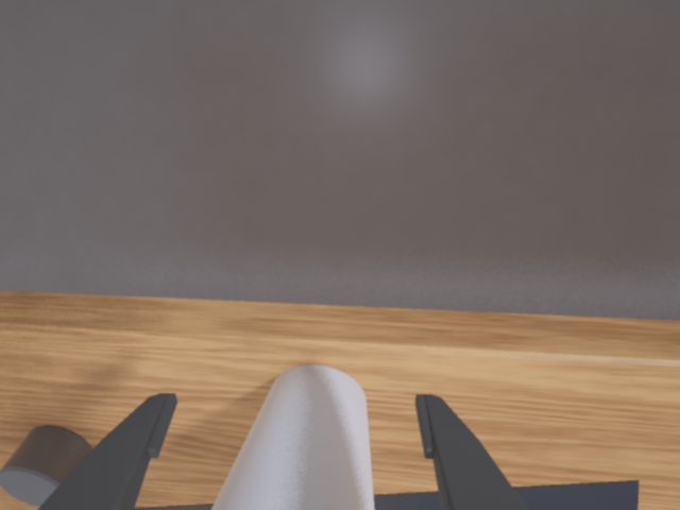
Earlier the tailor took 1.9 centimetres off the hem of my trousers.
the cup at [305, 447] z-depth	17.3 centimetres
